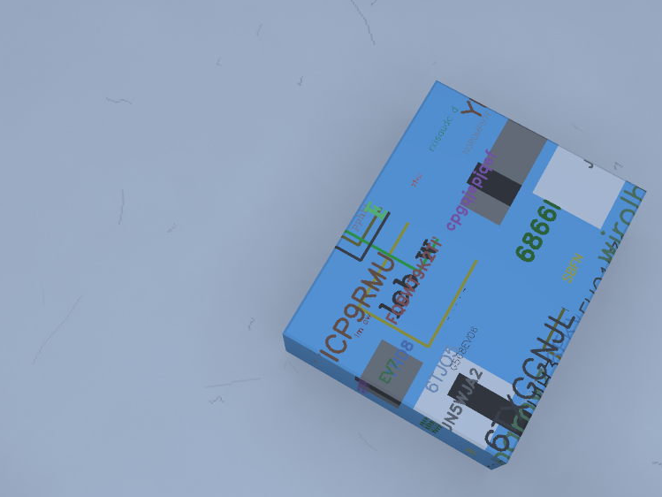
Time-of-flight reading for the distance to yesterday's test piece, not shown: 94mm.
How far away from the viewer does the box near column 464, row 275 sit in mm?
285mm
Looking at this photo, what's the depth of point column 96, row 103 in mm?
331mm
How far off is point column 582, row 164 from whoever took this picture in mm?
295mm
